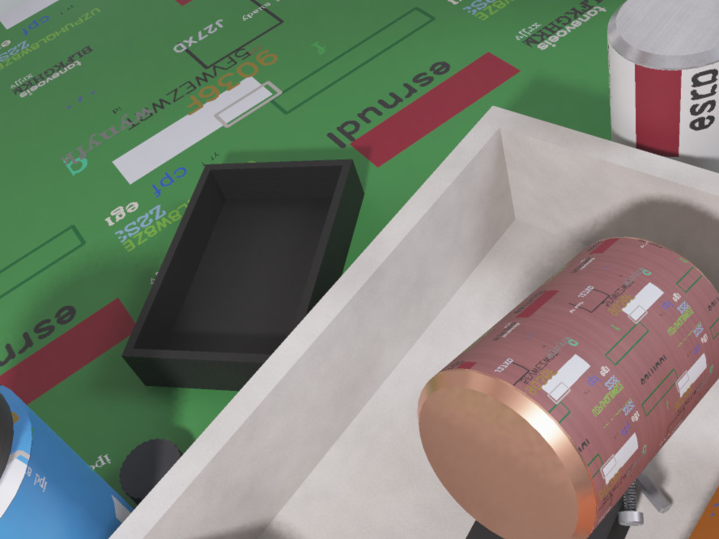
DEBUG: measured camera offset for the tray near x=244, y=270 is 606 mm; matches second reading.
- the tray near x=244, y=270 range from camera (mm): 606
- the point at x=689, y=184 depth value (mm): 452
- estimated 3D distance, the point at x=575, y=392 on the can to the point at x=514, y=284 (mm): 228
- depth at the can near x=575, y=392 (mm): 316
